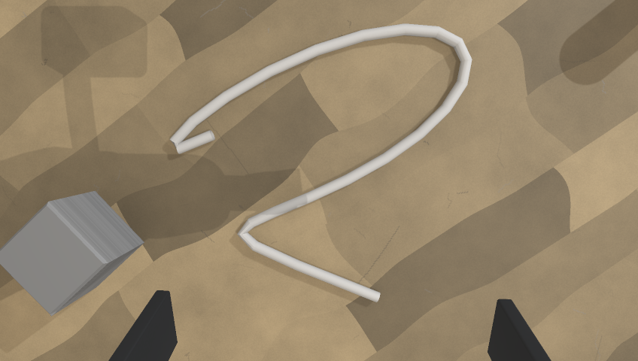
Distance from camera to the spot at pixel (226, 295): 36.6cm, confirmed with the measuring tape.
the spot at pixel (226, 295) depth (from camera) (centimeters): 36.6
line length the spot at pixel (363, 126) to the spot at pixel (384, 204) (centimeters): 7
